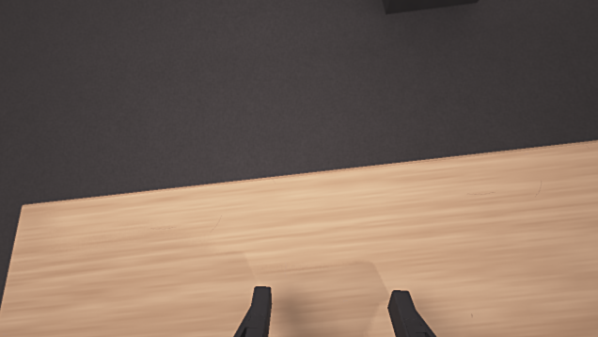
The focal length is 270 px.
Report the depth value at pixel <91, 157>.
Maybe 119.7 cm.
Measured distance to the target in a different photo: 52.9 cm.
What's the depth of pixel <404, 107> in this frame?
Around 118 cm.
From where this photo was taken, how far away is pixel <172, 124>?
Its depth is about 122.2 cm.
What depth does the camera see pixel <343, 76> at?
That's 124.4 cm.
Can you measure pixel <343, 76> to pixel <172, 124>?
I'd say 79.8 cm.
